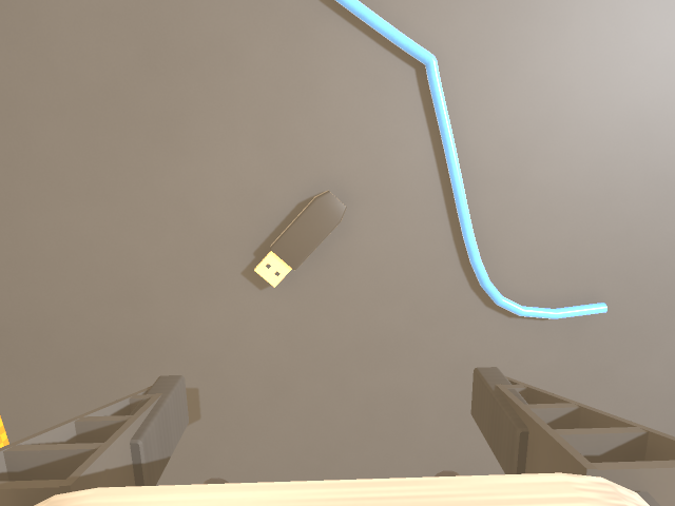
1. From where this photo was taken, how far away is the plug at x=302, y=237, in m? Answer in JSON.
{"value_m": 0.18}
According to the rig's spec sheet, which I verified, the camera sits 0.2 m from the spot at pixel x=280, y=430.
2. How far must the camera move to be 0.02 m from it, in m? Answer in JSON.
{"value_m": 0.18}
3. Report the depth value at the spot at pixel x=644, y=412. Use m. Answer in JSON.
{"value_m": 0.21}
